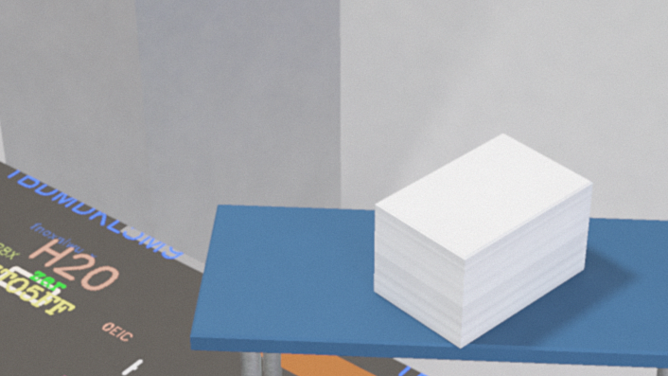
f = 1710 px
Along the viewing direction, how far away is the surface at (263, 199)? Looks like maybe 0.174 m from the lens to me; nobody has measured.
1.818 m
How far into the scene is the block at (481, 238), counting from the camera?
0.587 m
